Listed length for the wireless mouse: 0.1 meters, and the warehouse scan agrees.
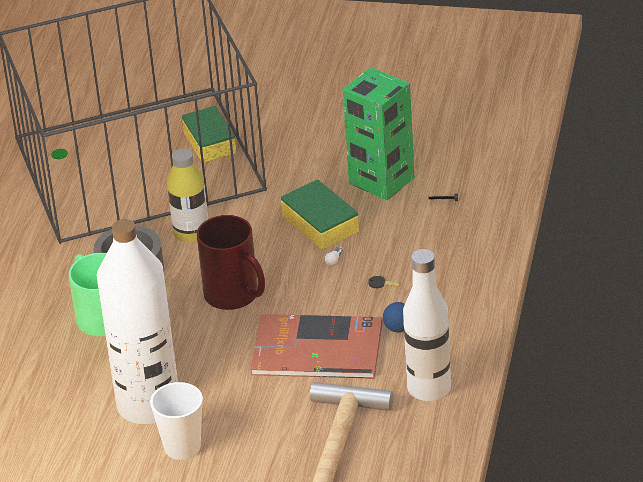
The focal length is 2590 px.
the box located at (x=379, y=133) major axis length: 0.2 meters
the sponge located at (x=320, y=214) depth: 3.8 meters
